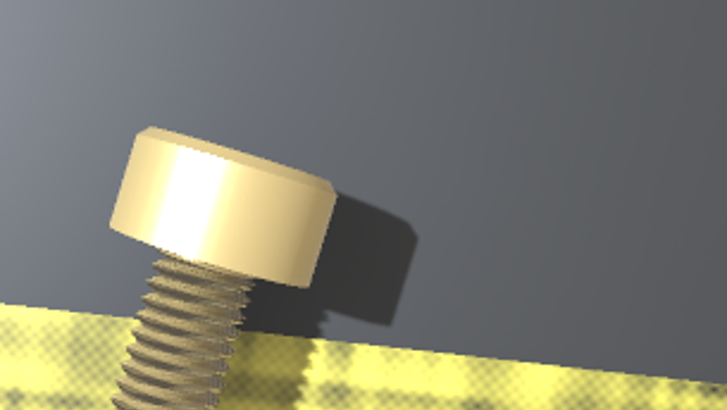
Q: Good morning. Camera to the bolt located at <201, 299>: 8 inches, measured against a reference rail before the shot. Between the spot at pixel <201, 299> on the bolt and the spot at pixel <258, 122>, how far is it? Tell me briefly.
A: It comes to 1.7 inches.
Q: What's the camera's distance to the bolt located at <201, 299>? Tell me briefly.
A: 8 inches from the camera.
